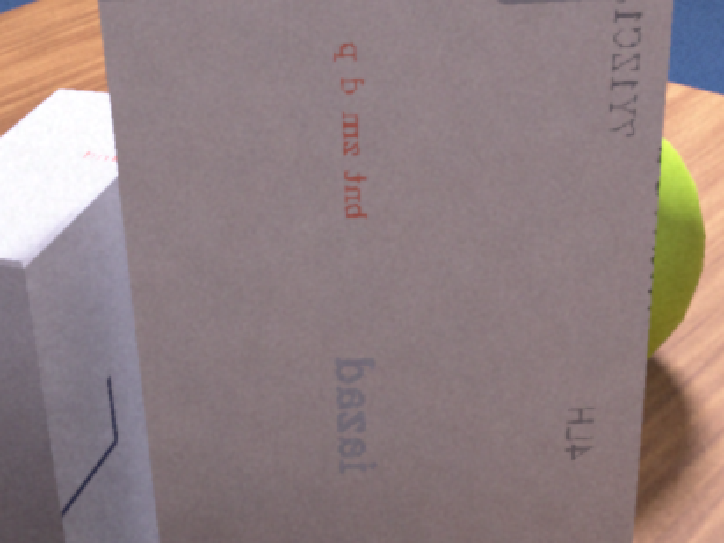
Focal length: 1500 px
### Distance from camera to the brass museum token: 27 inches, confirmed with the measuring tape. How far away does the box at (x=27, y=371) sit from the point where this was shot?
9.4 inches

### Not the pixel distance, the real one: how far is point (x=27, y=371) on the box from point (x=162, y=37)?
3 inches

